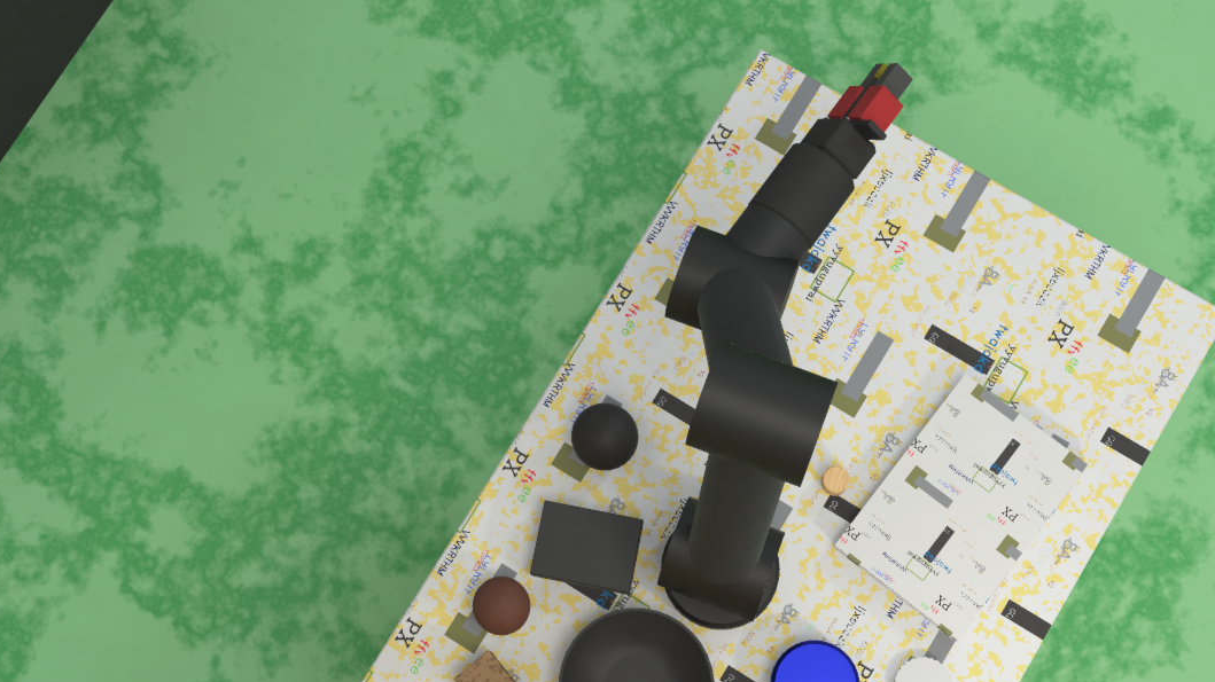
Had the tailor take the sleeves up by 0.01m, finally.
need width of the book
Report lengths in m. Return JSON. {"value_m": 0.15}
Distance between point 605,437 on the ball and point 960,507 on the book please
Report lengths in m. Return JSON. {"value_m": 0.35}
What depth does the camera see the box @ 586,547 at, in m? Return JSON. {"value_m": 2.21}
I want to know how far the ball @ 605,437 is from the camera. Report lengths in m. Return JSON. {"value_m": 2.2}
